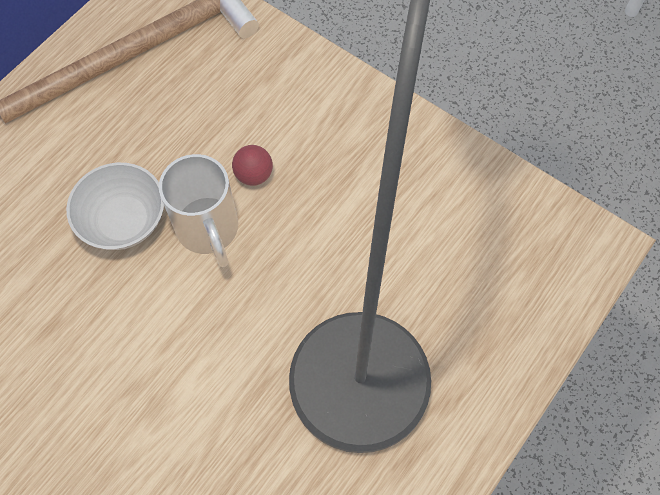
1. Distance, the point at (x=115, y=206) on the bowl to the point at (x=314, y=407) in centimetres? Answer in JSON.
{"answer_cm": 30.2}
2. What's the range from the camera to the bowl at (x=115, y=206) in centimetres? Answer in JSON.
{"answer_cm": 85.5}
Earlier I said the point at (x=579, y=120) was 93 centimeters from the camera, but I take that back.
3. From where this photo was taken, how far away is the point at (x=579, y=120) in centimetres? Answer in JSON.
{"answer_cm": 164.7}
